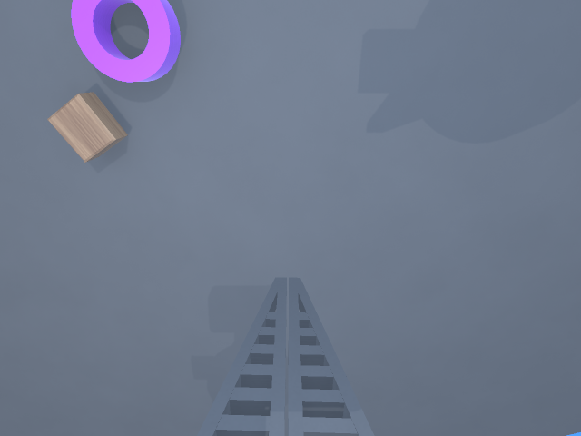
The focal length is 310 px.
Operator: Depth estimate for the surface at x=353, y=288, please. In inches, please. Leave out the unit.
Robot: 10.7
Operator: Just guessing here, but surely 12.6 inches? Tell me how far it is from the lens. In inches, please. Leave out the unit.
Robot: 10.7
